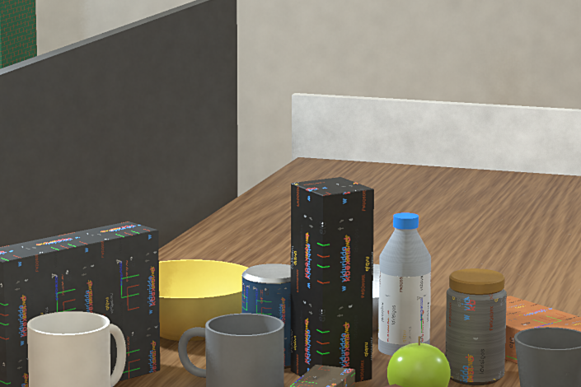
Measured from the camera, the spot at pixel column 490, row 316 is 7.3 feet away.
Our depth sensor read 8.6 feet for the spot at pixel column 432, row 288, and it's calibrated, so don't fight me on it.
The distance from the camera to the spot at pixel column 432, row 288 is 8.6 feet.
